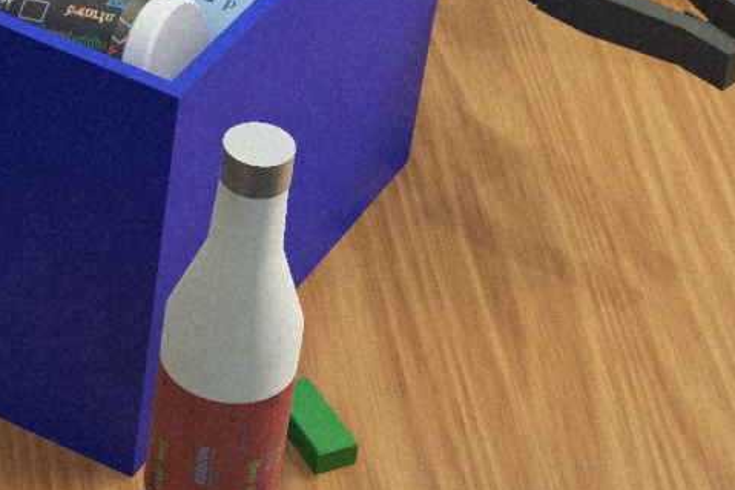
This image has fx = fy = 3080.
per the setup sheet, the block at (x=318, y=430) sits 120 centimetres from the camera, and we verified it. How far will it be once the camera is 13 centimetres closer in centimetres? 107 centimetres.
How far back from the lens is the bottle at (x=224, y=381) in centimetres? Around 107 centimetres.
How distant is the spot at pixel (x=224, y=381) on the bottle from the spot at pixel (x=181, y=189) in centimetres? Around 8 centimetres.
